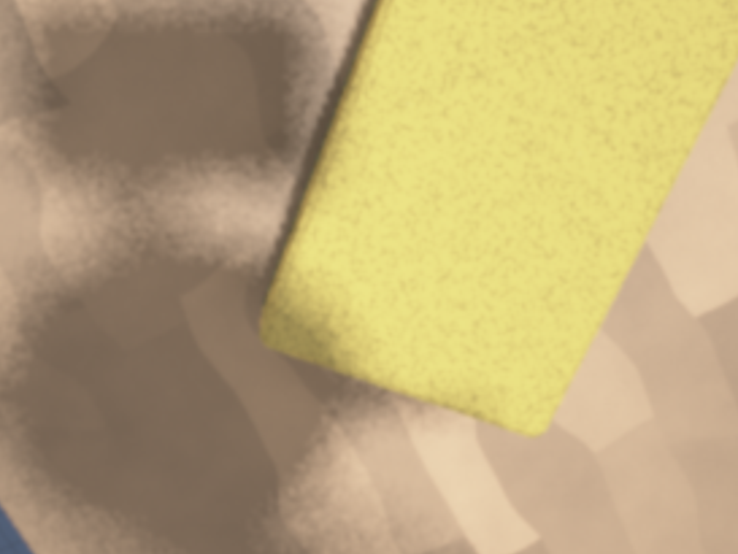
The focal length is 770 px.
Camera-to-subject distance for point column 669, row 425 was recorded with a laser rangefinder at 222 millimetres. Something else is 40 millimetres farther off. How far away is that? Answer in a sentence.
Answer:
It works out to 262 millimetres.
